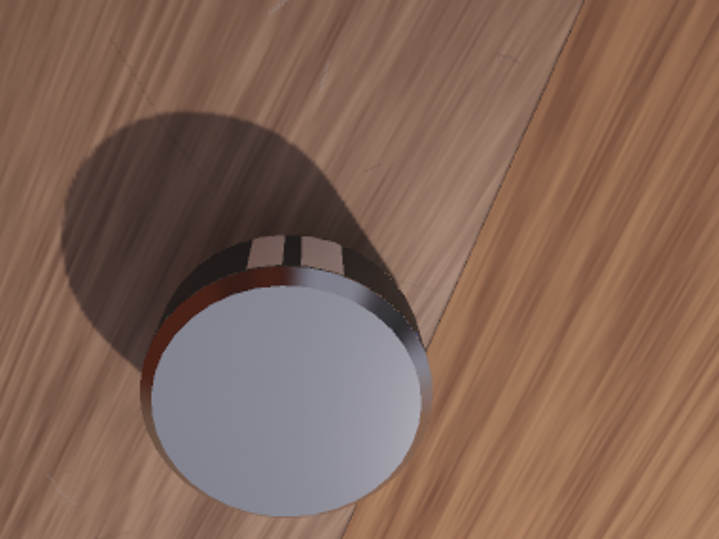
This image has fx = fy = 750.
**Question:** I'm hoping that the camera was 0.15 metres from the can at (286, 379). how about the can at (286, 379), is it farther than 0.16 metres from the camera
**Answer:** yes

